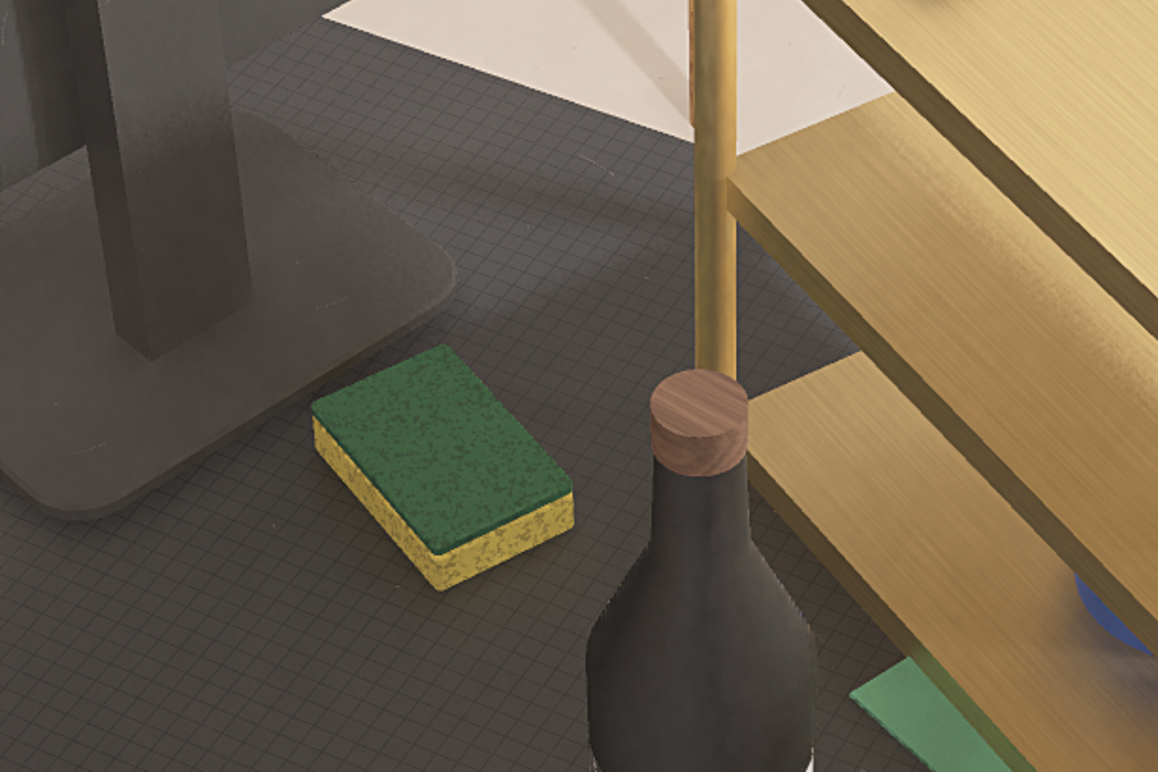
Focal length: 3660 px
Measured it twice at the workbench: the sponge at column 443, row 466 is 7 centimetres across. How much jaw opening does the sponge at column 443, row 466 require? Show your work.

Real size ≈ 7.0 cm (your figure)
No estimate is needed, so the answer is 7.0 cm.
